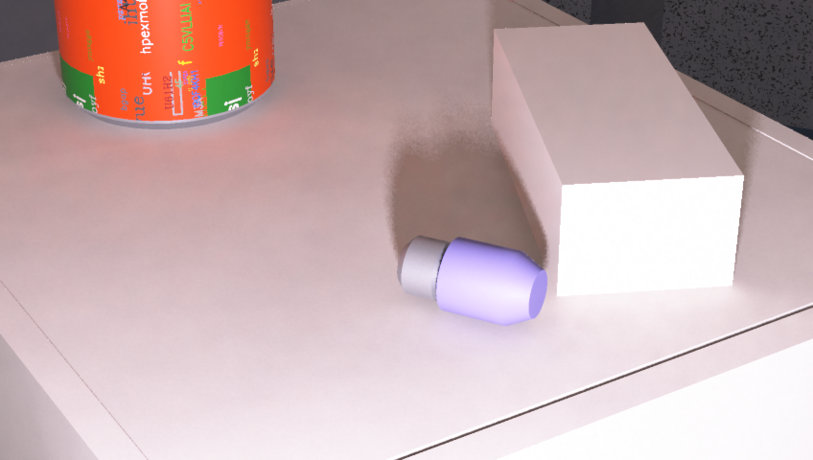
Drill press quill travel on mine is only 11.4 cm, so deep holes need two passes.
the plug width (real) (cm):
2
